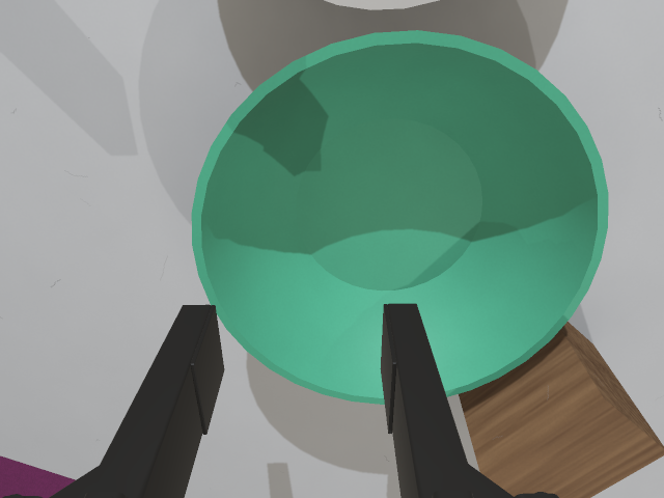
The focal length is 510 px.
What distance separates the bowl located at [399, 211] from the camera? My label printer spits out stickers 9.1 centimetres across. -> 18.6 centimetres.
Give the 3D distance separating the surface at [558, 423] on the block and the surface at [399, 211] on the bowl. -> 8.8 centimetres.
